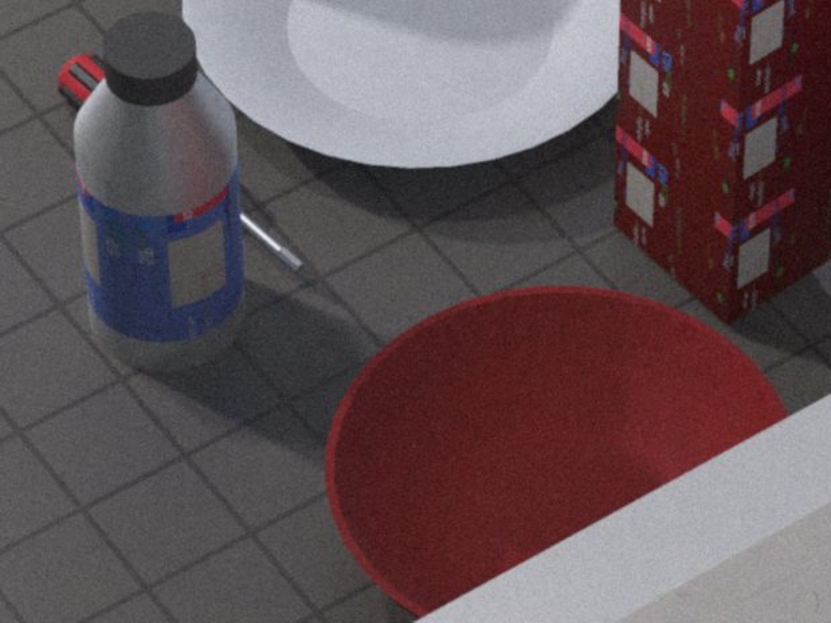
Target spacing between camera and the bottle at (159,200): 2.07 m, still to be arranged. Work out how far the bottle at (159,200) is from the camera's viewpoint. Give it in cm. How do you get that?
True span ≈ 5.2 cm
Edges: (79, 197), (237, 186)
Span in the image = √((237 − 79)² + (197 − 186)²) = 158 px
Focal length ≈ 5120 px
Distance from the camera = focal length × true span ÷ span in the image = 5120 × 5.2 ÷ 158 = 168.5 cm
